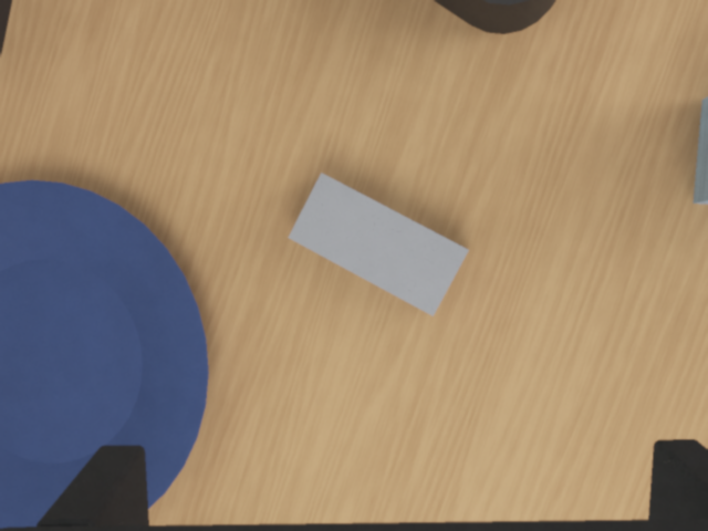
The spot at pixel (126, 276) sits 41.7 centimetres from the camera.
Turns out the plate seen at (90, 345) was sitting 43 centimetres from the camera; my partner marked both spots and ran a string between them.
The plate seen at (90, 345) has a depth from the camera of 43 centimetres.
